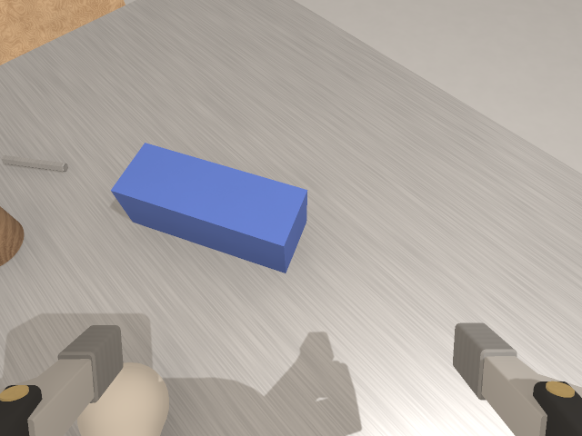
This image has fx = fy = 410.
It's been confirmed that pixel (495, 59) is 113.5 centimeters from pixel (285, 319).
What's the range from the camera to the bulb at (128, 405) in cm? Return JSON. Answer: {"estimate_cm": 11.5}
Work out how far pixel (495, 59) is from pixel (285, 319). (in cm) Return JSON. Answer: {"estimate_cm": 113.5}
